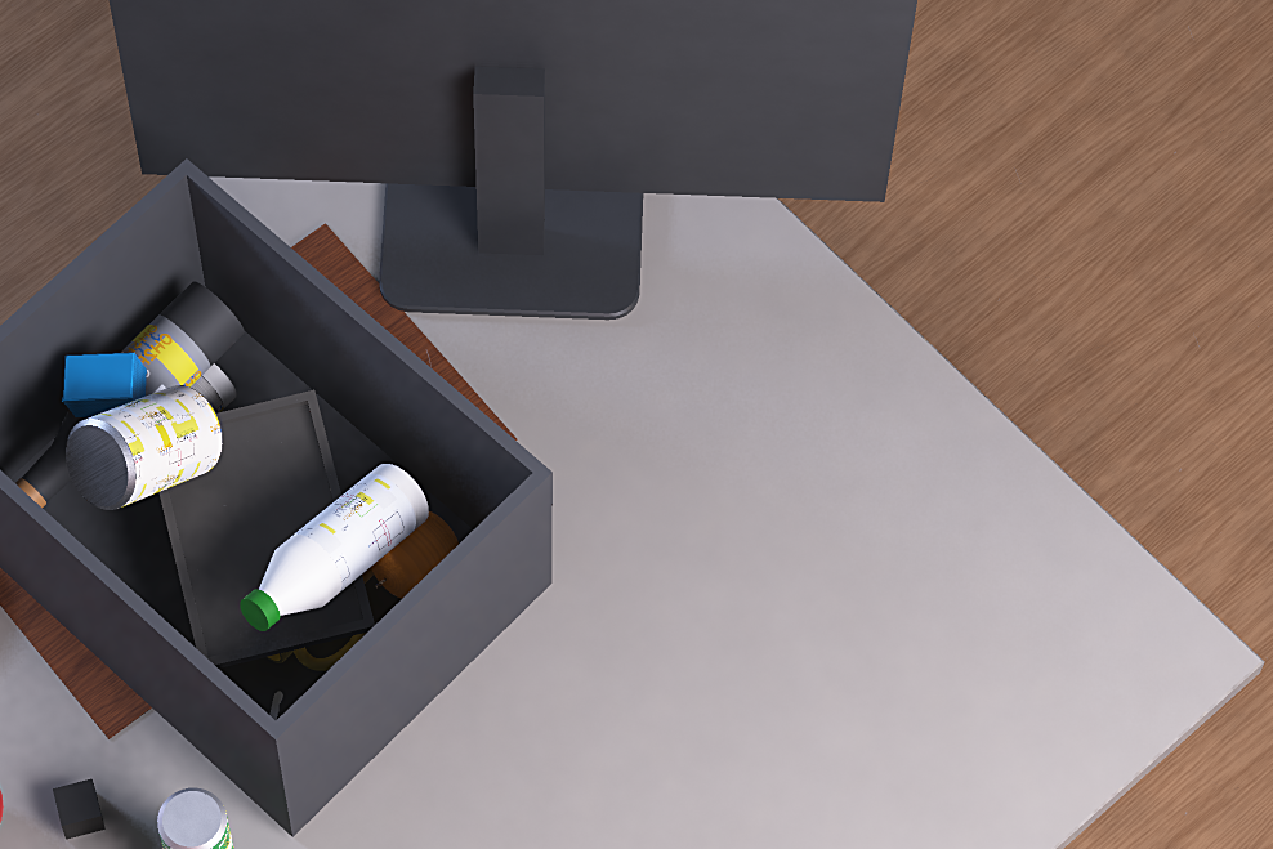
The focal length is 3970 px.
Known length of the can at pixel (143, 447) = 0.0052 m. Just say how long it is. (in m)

I think there's been a mix-up: it looks like 0.13 m, not 0.0052 m.

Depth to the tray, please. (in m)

Roughly 3.17 m from the viewpoint.

